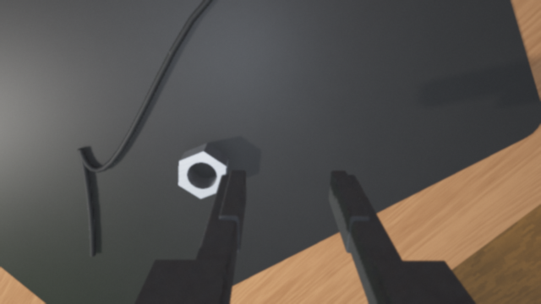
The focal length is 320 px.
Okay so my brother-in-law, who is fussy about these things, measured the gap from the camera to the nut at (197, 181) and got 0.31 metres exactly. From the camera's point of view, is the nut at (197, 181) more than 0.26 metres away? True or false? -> true
